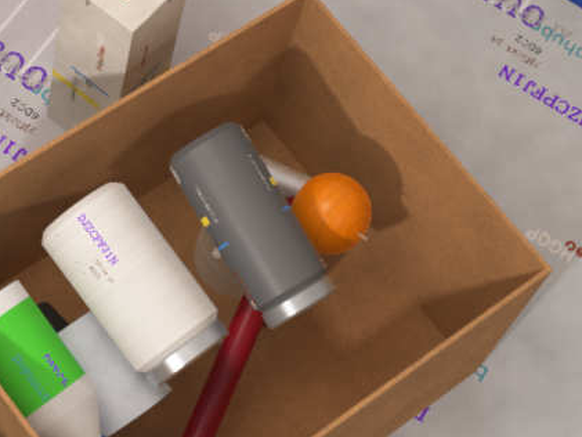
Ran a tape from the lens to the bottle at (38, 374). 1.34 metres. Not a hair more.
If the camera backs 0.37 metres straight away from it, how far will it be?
1.71 metres
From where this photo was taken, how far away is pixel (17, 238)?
1.5 metres
